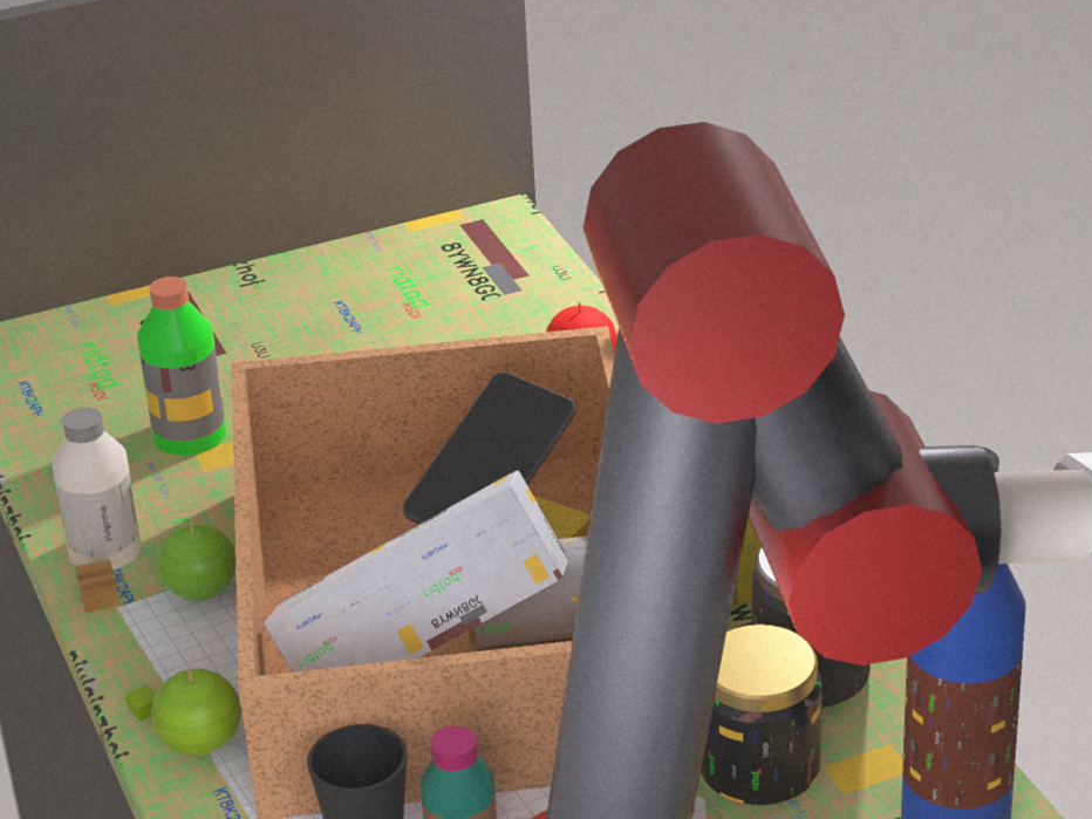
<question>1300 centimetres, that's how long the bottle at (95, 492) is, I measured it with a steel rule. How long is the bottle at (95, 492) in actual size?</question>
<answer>1300 centimetres can't be right. It looks like about 12 centimetres.</answer>
